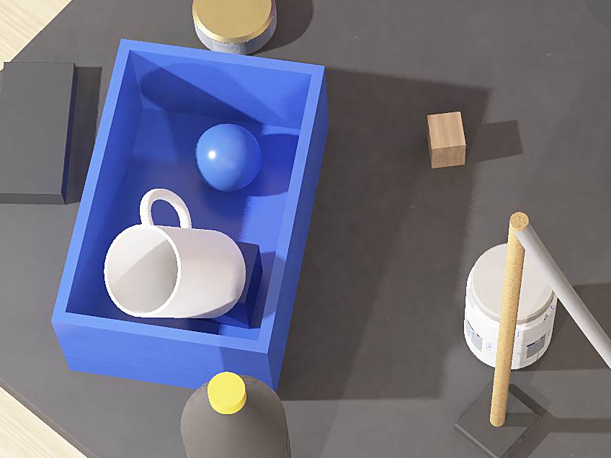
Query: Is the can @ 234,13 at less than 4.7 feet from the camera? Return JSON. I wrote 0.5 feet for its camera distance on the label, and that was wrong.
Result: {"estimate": false}
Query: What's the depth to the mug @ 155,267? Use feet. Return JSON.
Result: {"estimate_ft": 6.5}
